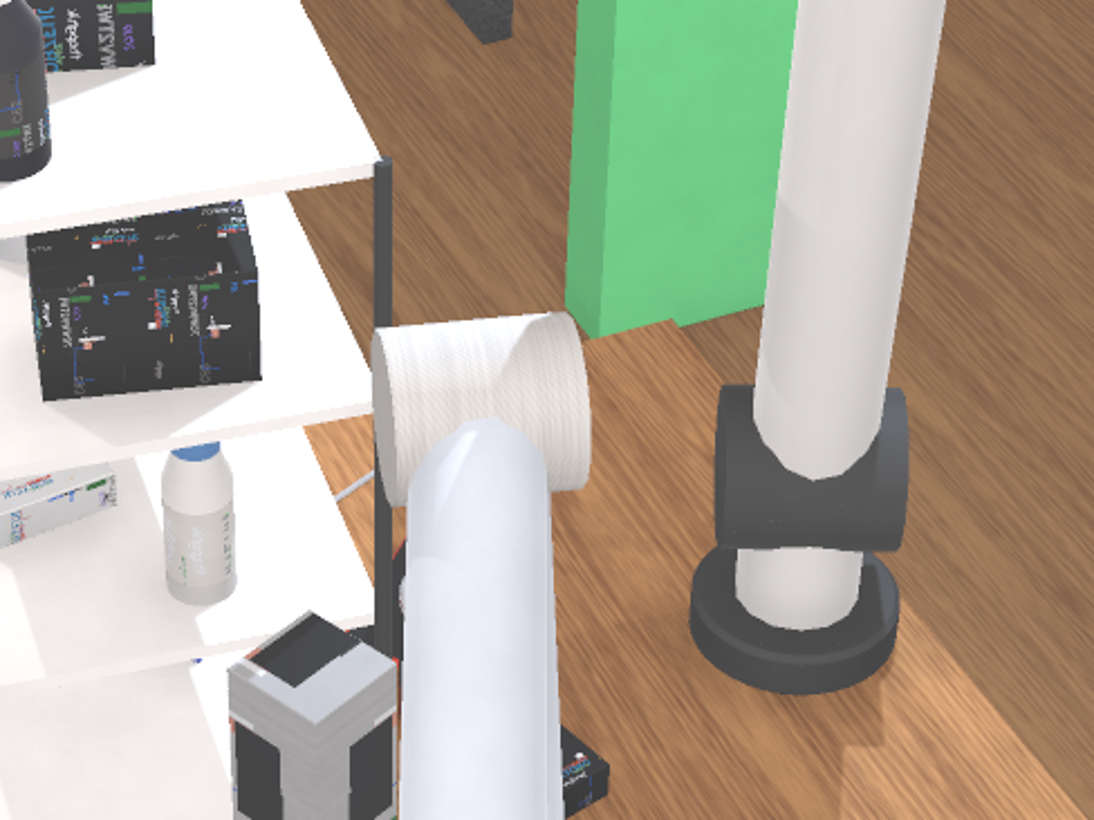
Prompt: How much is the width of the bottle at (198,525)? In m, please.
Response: 0.04

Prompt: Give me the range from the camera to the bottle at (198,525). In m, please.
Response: 1.9

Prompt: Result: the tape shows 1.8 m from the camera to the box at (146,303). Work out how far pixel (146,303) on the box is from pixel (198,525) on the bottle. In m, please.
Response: 0.16

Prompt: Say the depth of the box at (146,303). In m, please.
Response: 1.8

